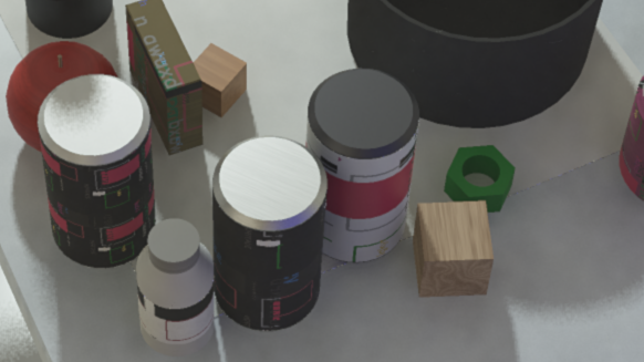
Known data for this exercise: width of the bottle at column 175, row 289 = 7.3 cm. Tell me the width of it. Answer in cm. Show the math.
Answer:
Actual span ≈ 7.3 cm (given)
There's nothing to calculate: the width is 7.3 cm.
